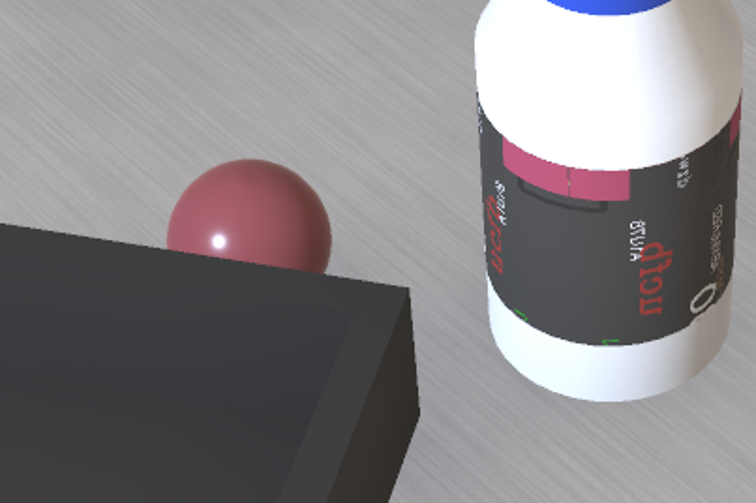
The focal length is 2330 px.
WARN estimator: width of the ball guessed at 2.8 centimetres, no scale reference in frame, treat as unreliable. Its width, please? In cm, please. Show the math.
Depth ≈ 42.8 cm
Edge pixels: (180, 199), (328, 222)
Size in the image = √((328 − 180)² + (222 − 199)²) = 150 px
Physical size = depth × size in the image / focal length = 42.8 × 150 / 2330 = 2.8 cm
